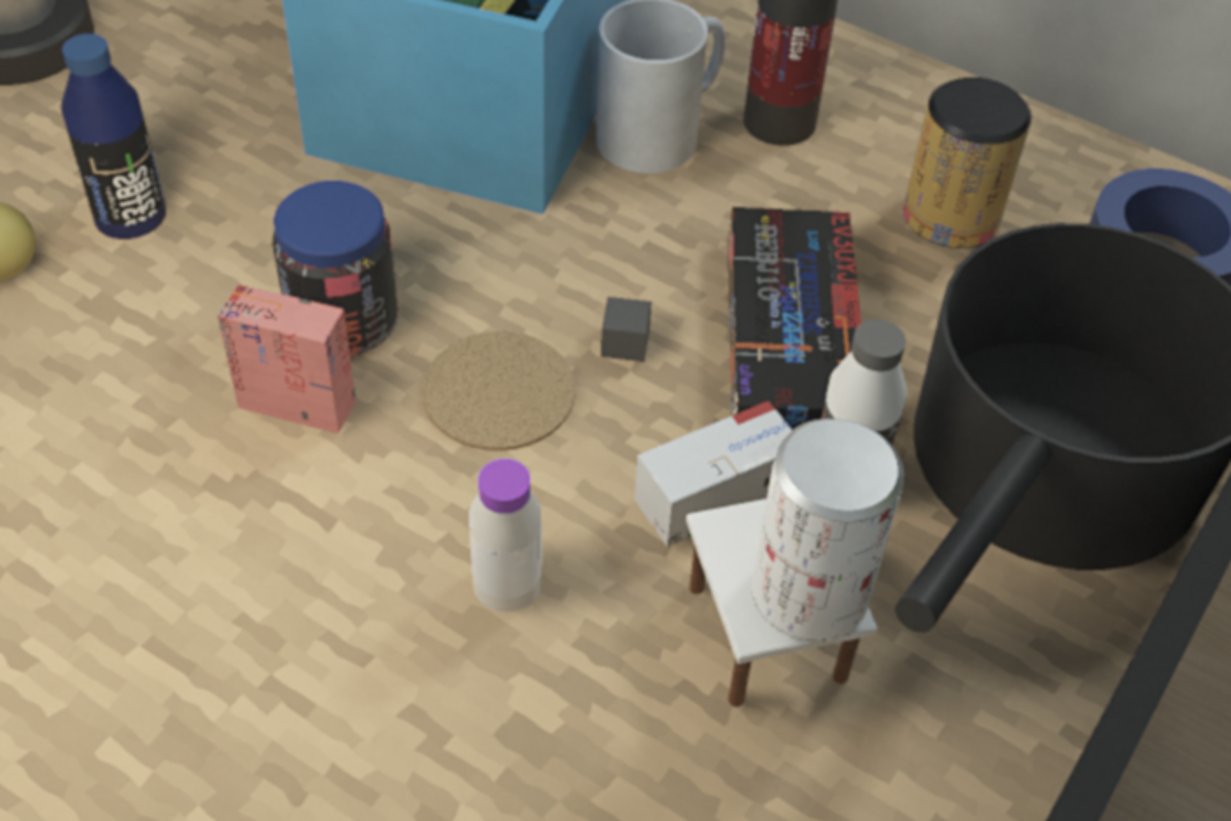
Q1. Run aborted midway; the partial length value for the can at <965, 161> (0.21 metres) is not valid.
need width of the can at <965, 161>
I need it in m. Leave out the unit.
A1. 0.072

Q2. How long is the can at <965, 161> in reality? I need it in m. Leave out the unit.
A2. 0.125

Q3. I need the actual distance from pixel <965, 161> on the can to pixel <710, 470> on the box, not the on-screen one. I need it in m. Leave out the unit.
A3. 0.317

